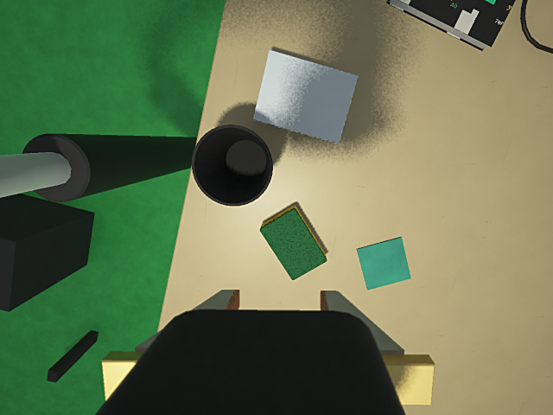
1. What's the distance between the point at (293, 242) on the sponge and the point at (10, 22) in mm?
1520 mm
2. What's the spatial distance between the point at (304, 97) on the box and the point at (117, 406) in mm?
374 mm
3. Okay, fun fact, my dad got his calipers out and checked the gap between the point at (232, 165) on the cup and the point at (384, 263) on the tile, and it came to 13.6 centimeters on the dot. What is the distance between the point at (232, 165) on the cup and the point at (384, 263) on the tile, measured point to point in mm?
136 mm
